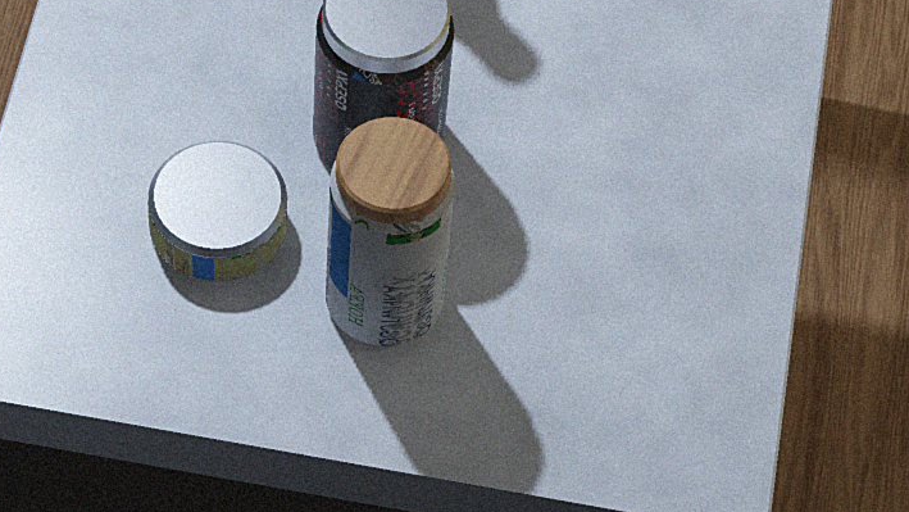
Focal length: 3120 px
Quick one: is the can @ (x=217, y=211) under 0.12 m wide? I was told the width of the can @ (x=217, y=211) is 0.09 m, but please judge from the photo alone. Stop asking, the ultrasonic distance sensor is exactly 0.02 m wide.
yes
